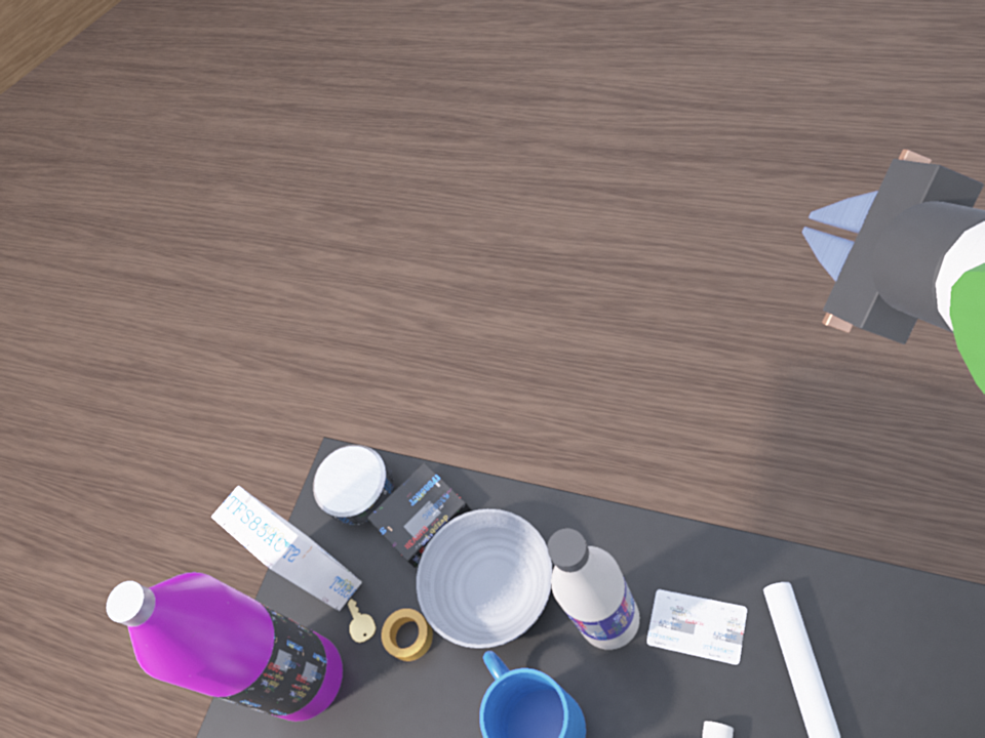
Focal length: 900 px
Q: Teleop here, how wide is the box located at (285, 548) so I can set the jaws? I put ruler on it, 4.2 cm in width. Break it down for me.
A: Real size = 4.2 cm (from the question)
So the width is 4.2 cm.
